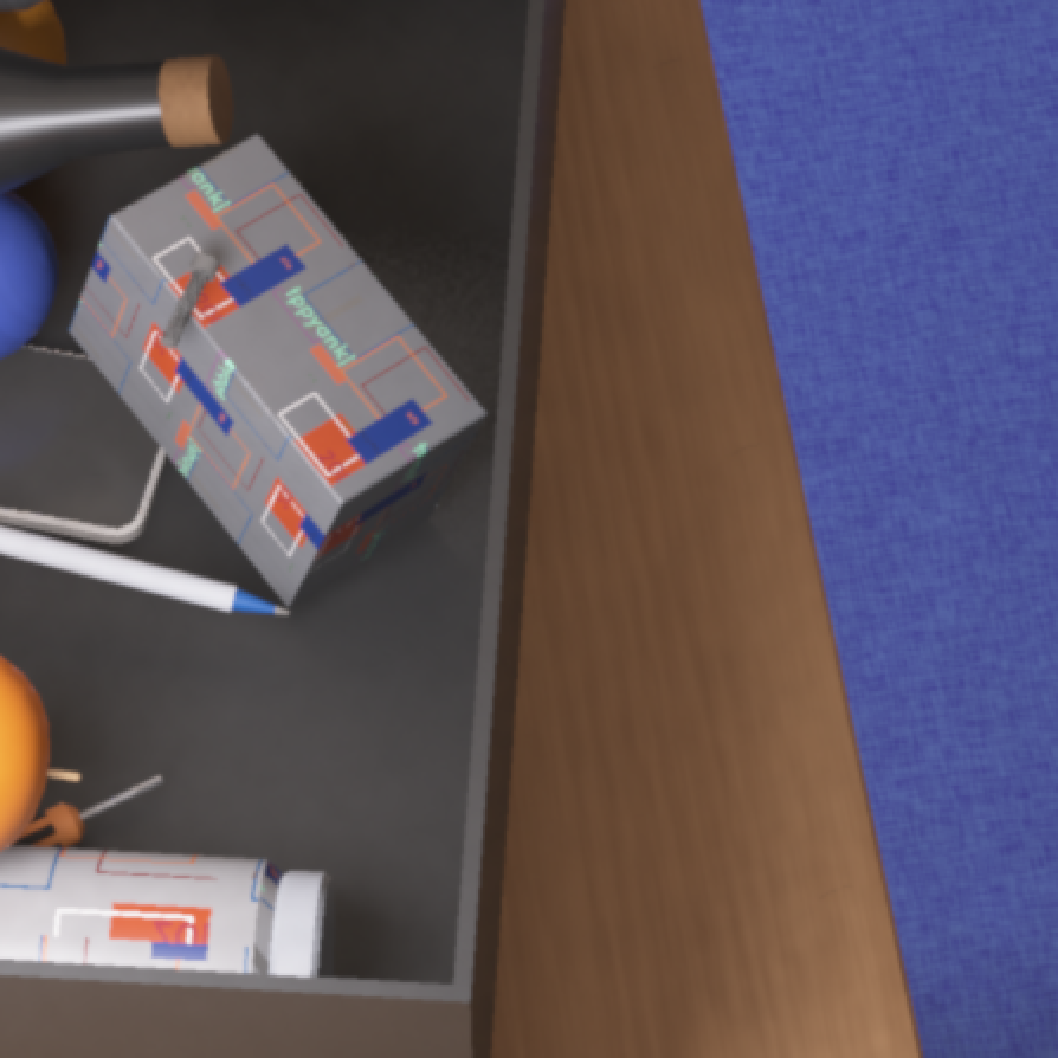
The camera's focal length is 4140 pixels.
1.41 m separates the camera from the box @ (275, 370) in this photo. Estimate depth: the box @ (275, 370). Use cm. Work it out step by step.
Distance from the camera ≈ 141.0 cm, as given
No estimate is needed, so the answer is 141.0 cm.
